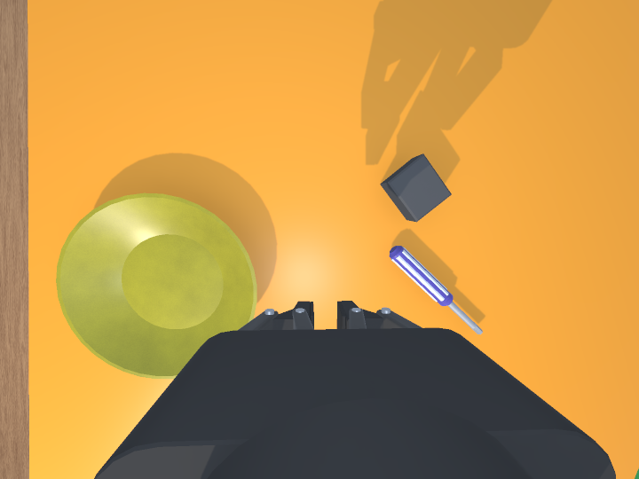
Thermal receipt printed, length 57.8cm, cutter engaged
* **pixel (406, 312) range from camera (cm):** 23.9
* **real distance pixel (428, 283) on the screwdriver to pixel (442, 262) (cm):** 2.9
